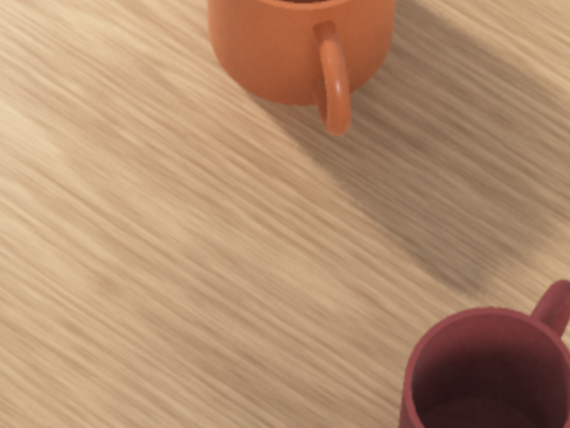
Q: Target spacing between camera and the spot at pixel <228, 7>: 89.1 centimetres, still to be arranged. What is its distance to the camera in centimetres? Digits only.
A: 121.5
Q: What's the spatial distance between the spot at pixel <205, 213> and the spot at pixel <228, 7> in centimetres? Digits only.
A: 9.3
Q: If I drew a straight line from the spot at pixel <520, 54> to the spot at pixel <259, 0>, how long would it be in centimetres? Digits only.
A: 14.9
